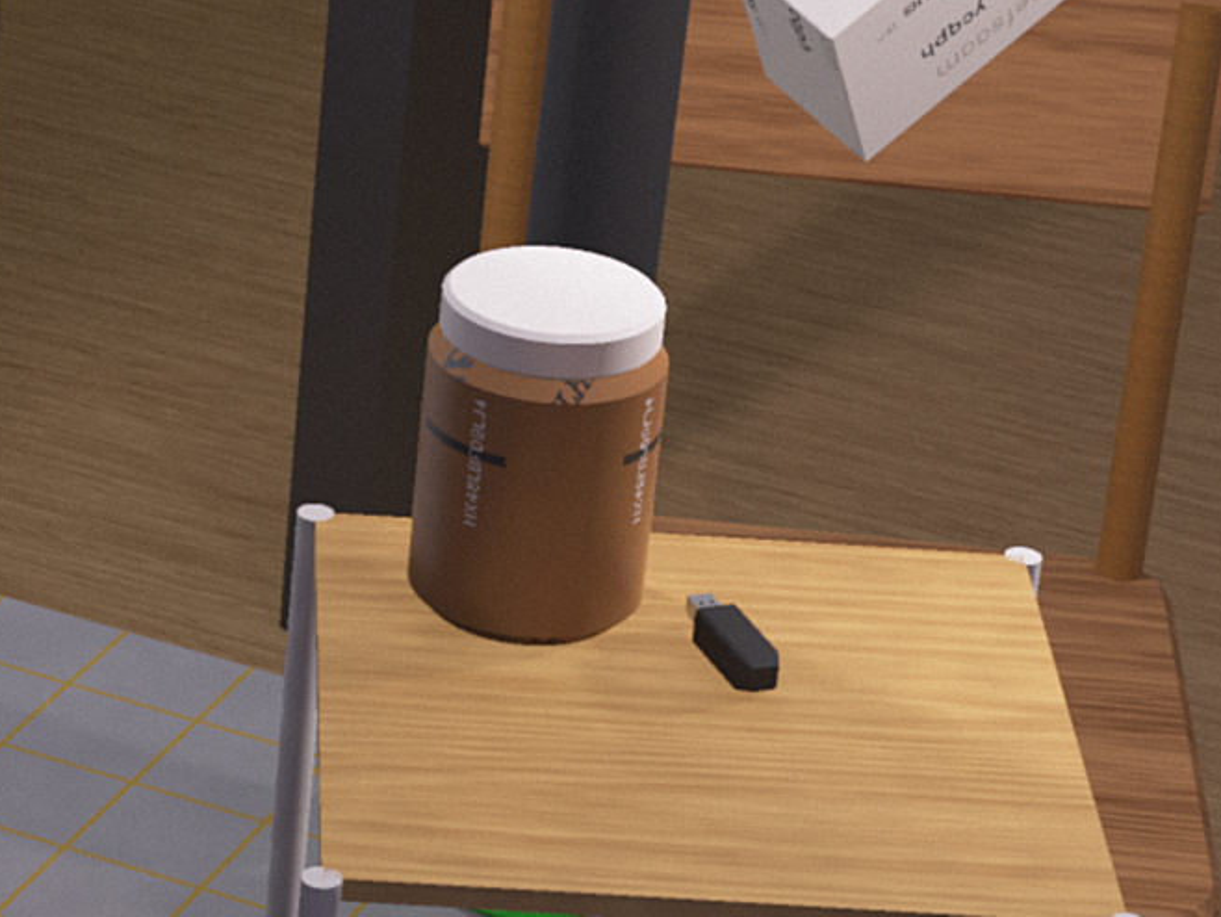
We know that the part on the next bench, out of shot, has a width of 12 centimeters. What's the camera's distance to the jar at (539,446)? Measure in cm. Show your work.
Actual size ≈ 7.1 cm
Edge pixels: (419, 435), (657, 457)
Size in pixels = √((657 - 419)² + (457 - 435)²) = 239 px
Focal length ≈ 5180 px
Depth = focal length × actual size / size in pixels = 5180 × 7.1 / 239 = 153.9 cm
